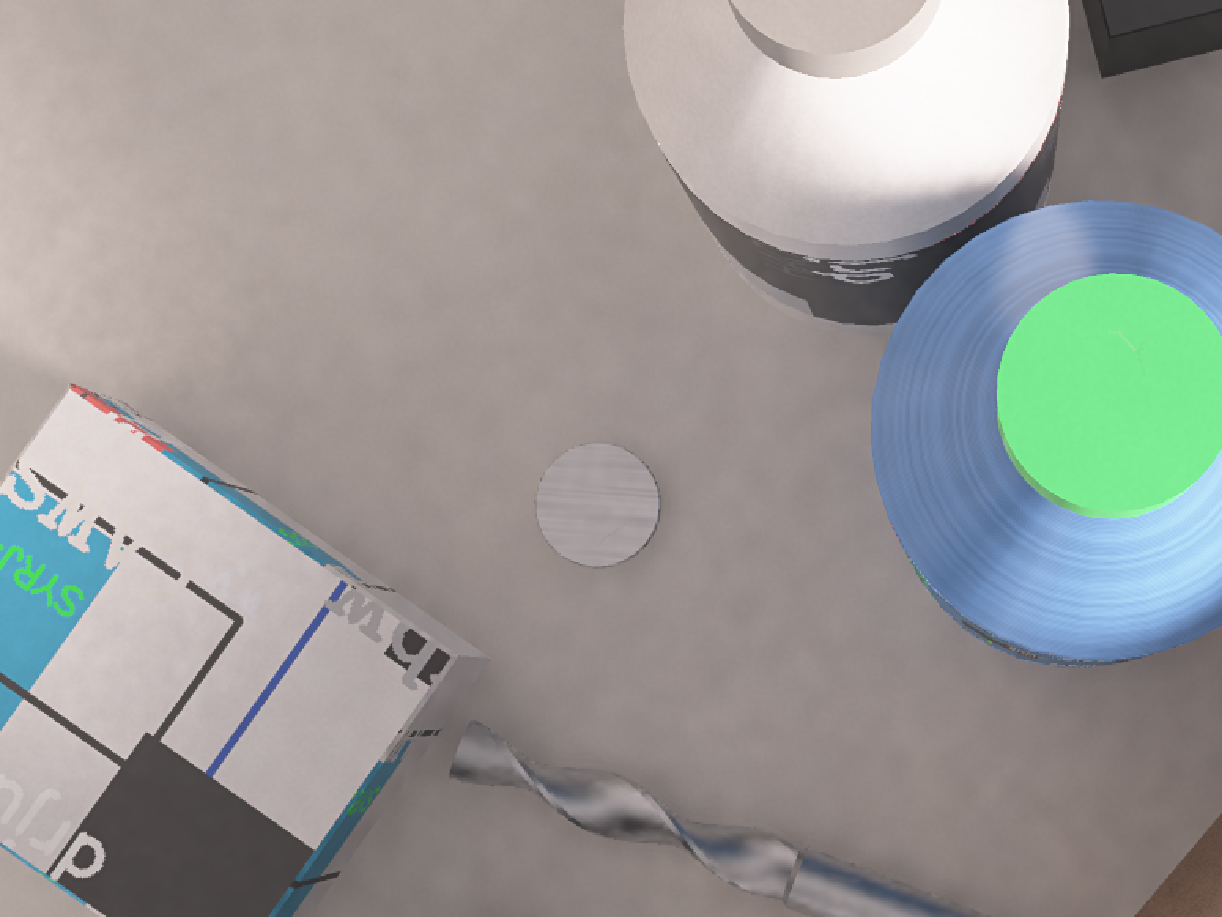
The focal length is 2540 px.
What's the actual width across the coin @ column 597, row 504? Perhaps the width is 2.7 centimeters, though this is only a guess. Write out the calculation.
Distance ≈ 45.9 cm
Edges: (536, 504), (660, 504)
Size in the image = 660 - 536 = 124 px
Real size = distance · size in the image / focal length = 45.9 · 124 / 2540 = 2.2 cm
